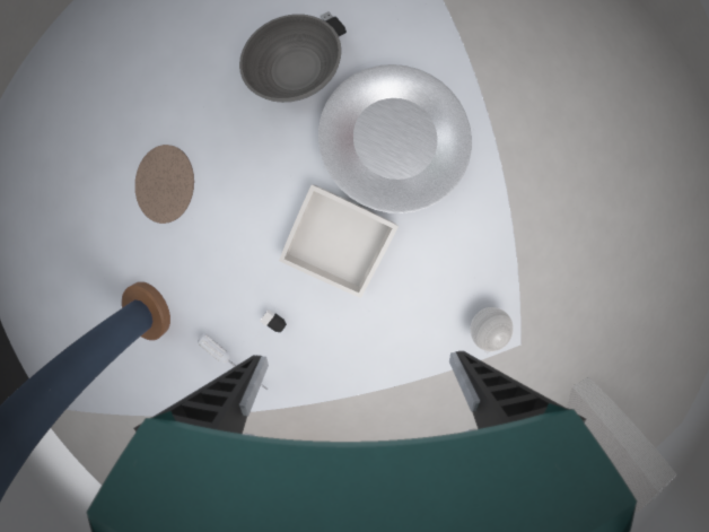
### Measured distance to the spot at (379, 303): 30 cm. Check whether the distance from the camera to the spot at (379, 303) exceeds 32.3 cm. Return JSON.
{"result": false}

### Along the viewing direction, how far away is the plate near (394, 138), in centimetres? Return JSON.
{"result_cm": 24.8}

